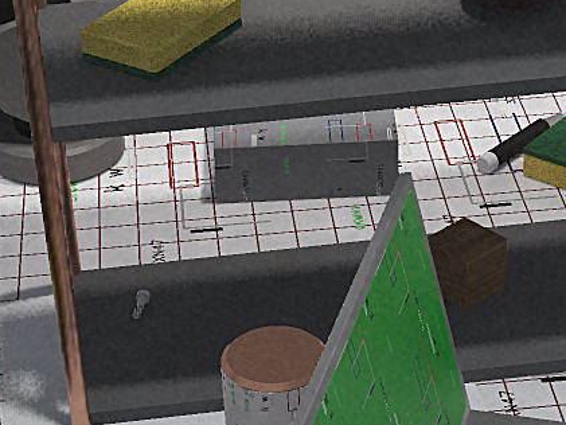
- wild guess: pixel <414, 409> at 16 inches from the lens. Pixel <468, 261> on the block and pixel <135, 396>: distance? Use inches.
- 11 inches.
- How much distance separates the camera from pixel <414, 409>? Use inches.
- 46.5 inches.
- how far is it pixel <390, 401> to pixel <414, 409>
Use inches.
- 2 inches.
